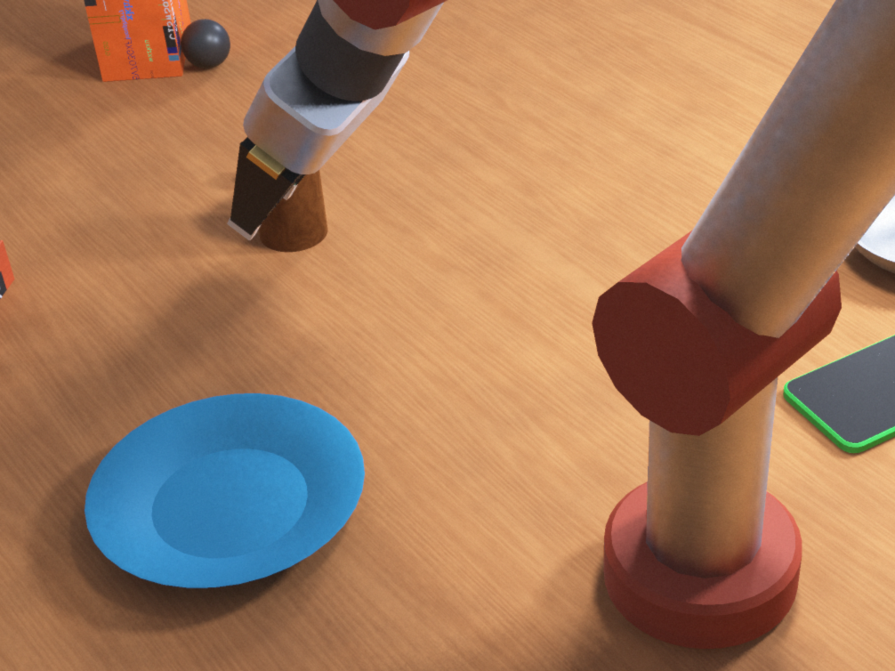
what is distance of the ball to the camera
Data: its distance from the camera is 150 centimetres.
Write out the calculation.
Distance = 150.0 cm (your figure)
So the depth is 150.0 cm.
